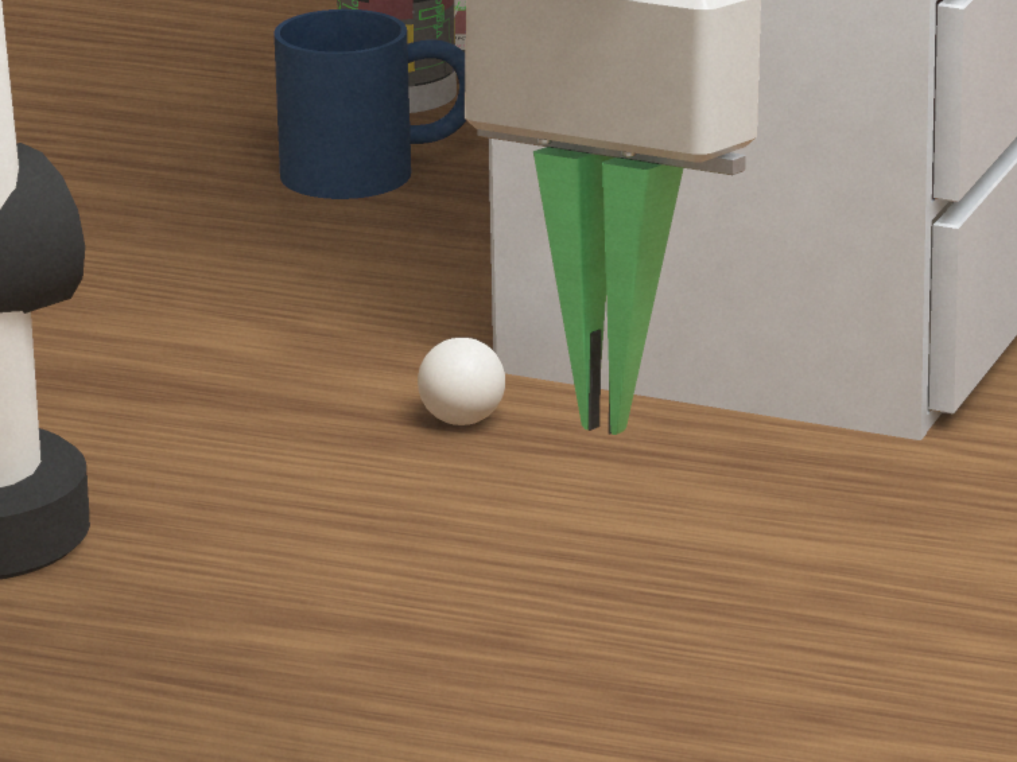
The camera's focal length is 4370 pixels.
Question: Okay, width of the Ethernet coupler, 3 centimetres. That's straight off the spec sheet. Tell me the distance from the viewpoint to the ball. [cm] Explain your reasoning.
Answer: Physical span ≈ 3.9 cm
Edge pixels: (431, 411), (492, 350)
Span in the image = √((492 - 431)² + (411 - 350)²) = 86 px
Distance = focal length · physical span / span in the image = 4370 · 3.9 / 86 = 198.2 cm
